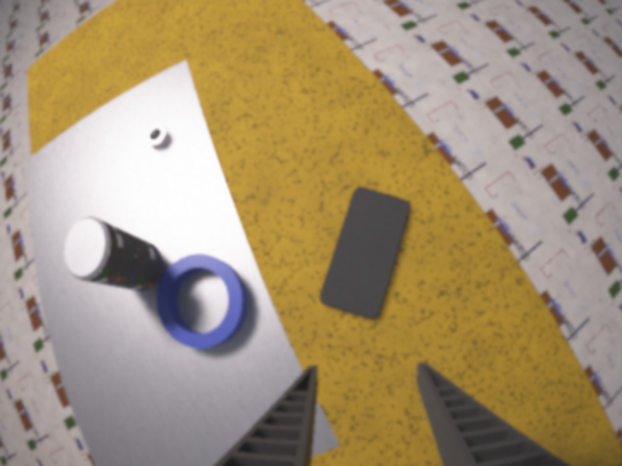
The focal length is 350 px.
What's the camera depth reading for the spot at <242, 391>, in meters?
Approx. 0.38m

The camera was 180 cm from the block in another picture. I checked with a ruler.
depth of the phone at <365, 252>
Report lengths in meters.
Approx. 0.396m

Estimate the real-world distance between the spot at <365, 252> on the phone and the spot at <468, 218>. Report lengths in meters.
Approx. 0.135m

